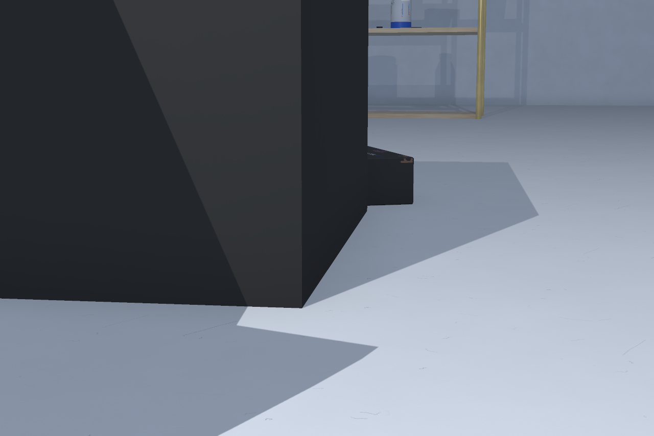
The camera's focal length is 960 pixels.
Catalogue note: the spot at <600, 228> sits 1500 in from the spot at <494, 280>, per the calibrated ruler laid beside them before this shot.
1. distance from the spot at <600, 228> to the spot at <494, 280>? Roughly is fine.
About 7 in, going by the photo. Is 1500 in a typo?
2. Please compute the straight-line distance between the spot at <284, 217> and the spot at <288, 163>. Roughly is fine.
about 1 in
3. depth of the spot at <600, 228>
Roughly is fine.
about 24 in
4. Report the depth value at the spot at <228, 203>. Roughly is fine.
about 16 in
